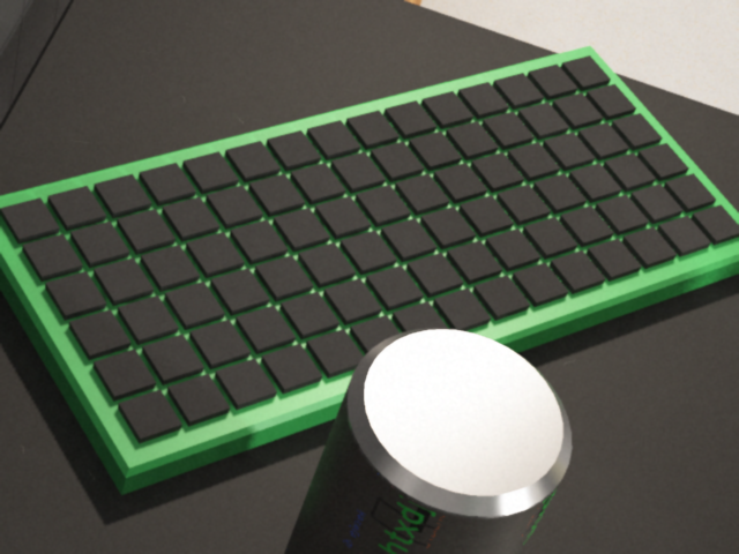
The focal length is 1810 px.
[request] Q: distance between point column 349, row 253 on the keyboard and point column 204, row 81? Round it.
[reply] Around 12 centimeters.
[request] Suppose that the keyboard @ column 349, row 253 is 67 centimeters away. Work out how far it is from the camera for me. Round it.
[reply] 67 centimeters.
